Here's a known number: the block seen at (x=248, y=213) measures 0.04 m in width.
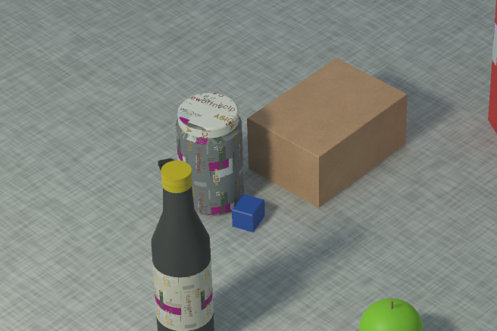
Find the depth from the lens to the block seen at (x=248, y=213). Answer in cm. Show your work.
Real size: about 4.0 cm (as stated)
Edge pixels: (233, 208), (263, 217)
Size in pixels = sqrt((263 - 233)^2 + (217 - 208)^2) = 31 px
Focal length: about 1990 px
Distance = focal length * real size / size in pixels = 1990 * 4.0 / 31 = 256.8 cm
